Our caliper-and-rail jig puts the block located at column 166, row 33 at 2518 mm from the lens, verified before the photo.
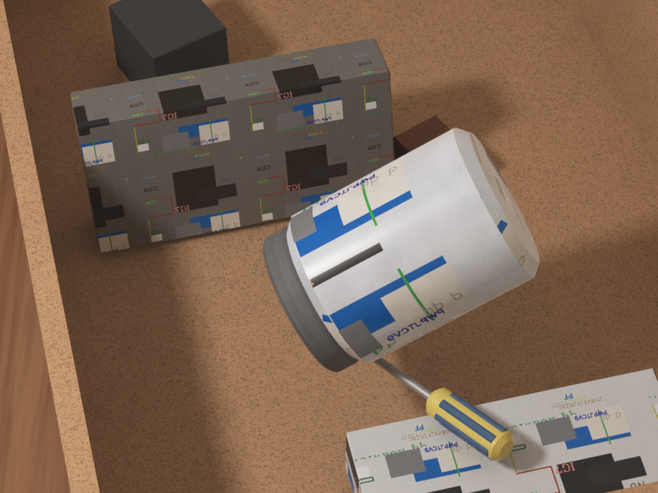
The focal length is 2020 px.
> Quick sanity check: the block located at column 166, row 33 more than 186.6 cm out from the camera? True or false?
True
